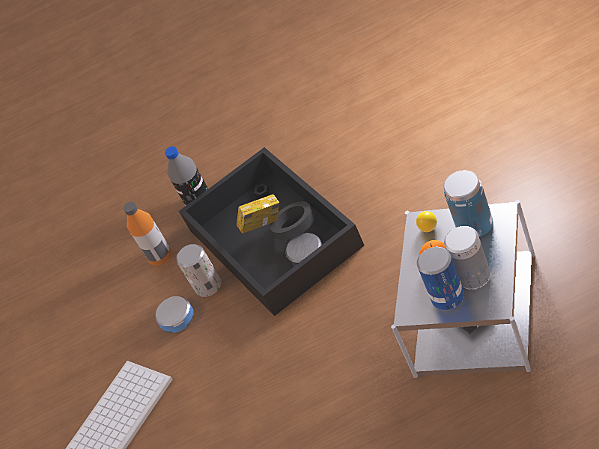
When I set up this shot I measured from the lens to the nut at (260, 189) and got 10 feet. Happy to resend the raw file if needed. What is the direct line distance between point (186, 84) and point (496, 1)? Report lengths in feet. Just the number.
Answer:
2.8
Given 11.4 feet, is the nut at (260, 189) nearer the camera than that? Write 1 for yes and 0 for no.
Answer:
1
